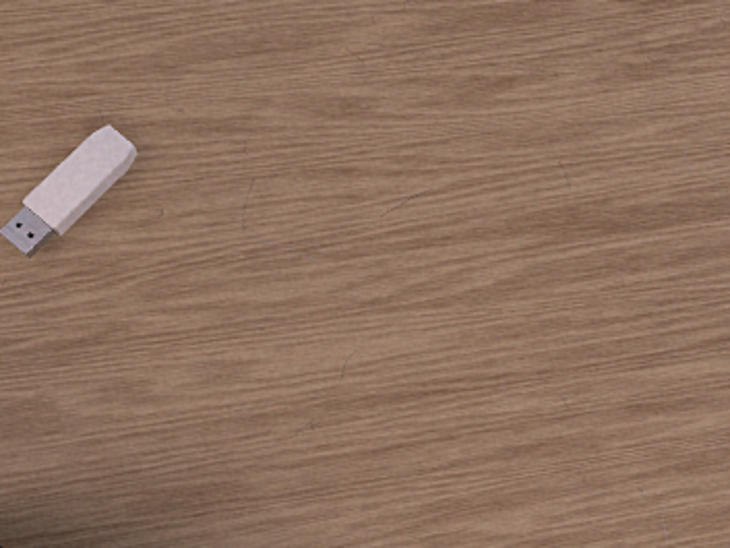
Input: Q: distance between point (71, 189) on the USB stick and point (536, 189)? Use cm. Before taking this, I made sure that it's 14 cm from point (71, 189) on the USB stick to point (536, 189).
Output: 14
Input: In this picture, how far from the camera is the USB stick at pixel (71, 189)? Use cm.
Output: 23.4
